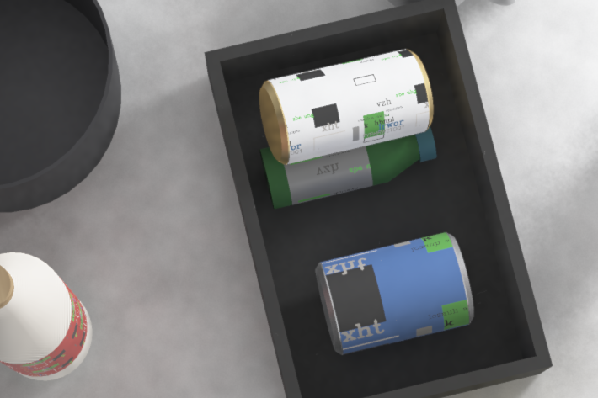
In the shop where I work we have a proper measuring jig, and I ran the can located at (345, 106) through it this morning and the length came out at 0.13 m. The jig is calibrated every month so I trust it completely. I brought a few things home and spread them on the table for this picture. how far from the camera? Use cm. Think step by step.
Physical size ≈ 13.0 cm (given)
Edges: (263, 125), (429, 87)
Size in the image = √((429 − 263)² + (125 − 87)²) = 170 px
Focal length ≈ 1900 px
Depth = focal length × physical size ÷ size in the image = 1900 × 13.0 ÷ 170 = 145.3 cm
